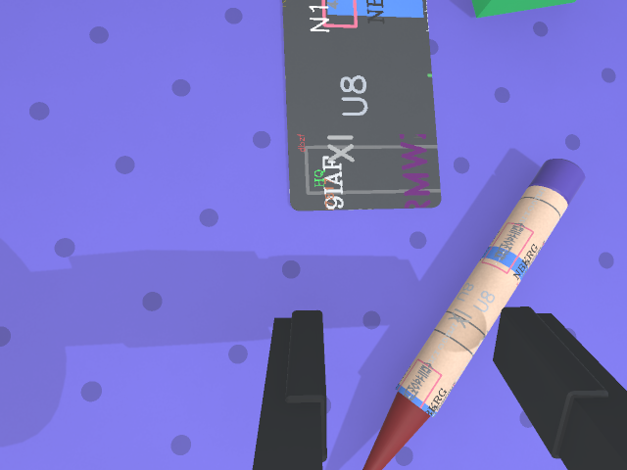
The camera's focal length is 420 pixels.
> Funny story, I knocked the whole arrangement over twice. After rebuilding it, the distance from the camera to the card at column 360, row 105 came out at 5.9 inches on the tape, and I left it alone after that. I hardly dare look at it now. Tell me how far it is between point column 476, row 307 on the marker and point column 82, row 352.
Straight line: 4.9 inches.
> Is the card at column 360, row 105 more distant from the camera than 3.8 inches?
yes
